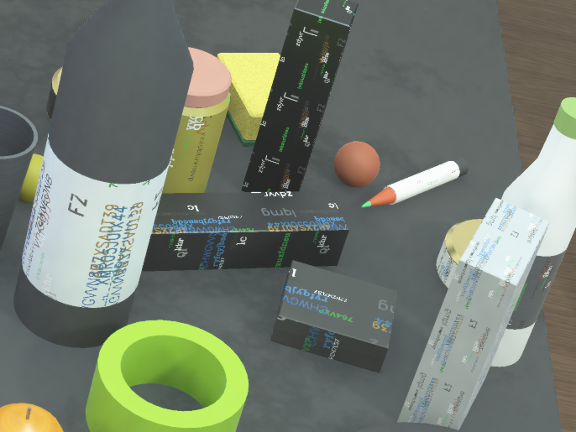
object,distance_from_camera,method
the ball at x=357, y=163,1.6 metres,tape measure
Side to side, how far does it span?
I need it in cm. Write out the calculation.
Depth ~ 160.0 cm (as stated)
Edge pixels: (334, 164), (379, 164)
Span in the image = 379 - 334 = 45 px
Focal length ~ 1880 px
Real span = depth * span in the image / focal length = 160.0 * 45 / 1880 = 3.8 cm
